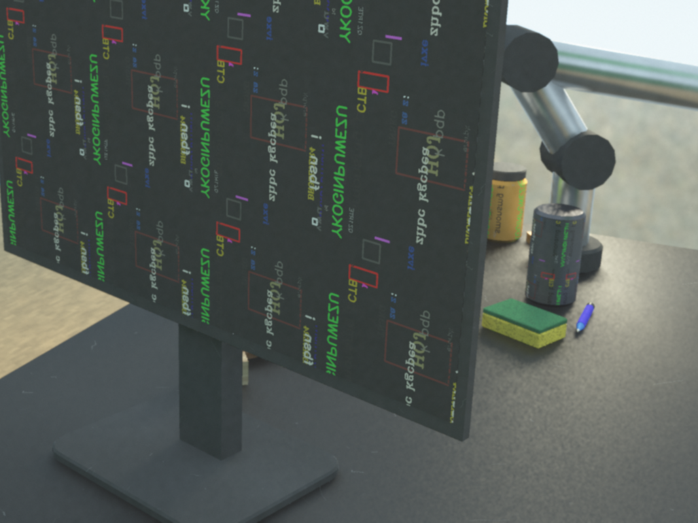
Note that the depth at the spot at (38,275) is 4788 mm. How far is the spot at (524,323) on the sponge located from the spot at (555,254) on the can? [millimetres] 163 mm
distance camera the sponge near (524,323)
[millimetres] Depth: 1470 mm.
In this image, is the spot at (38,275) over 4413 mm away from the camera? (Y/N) Y
